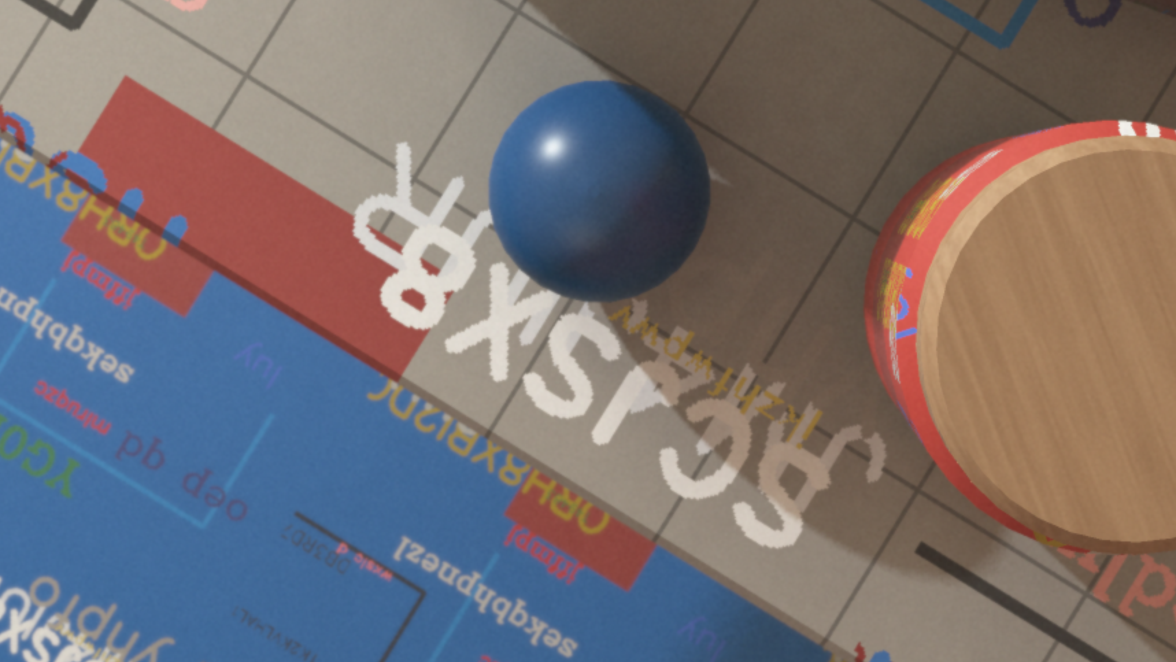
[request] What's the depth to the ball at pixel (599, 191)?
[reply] Looks like 0.463 meters.
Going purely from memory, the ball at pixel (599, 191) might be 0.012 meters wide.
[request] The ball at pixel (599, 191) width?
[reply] It measures about 0.039 meters.
